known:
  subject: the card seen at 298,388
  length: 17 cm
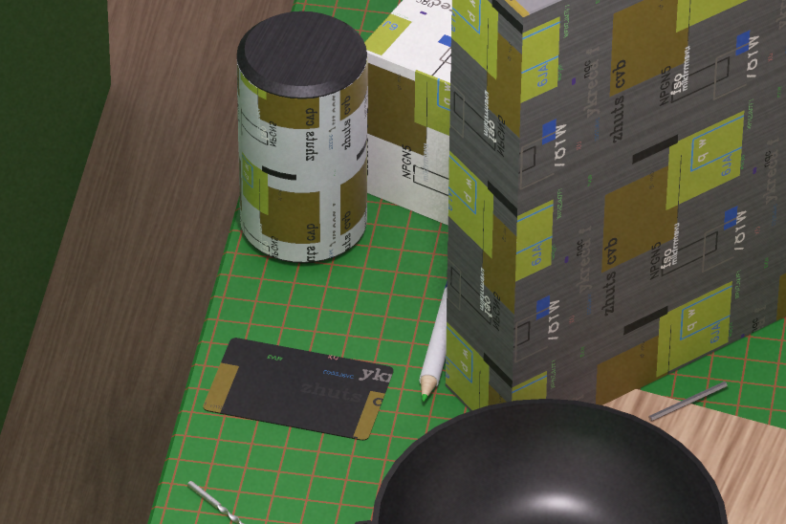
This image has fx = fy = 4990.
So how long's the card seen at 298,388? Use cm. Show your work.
True size: about 17.0 cm (as stated)
So the length is 17.0 cm.
